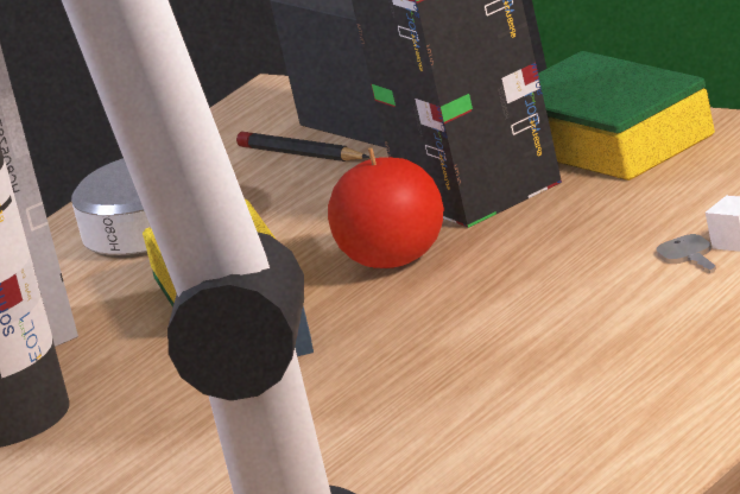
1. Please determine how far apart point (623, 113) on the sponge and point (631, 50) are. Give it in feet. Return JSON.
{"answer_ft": 1.7}
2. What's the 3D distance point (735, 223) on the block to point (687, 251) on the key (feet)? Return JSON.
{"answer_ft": 0.1}
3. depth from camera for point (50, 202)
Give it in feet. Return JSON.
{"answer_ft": 15.8}
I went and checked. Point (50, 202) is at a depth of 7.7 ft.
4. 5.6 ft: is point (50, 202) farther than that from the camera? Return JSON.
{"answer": true}
